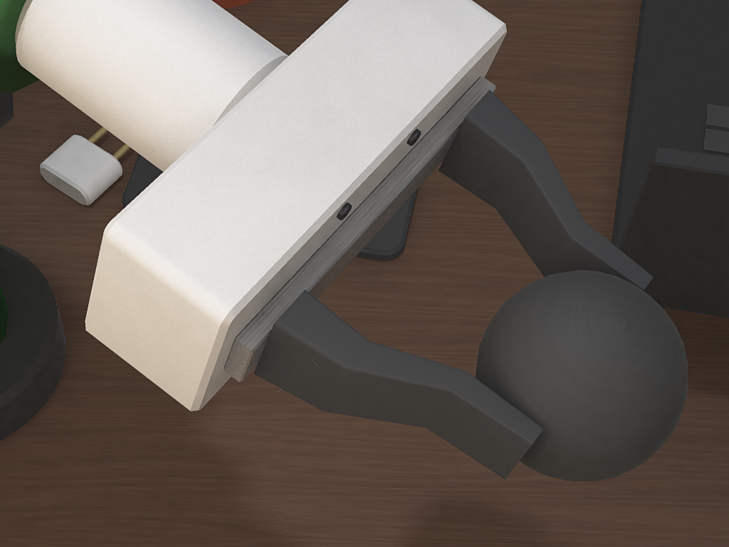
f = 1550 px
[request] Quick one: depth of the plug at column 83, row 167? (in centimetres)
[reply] 86.8 centimetres
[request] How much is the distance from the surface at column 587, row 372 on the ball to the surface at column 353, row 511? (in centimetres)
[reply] 39 centimetres
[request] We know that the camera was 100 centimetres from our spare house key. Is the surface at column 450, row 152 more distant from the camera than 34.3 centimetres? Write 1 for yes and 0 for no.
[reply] 1
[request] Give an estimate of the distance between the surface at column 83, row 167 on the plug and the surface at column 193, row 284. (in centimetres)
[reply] 51.2 centimetres
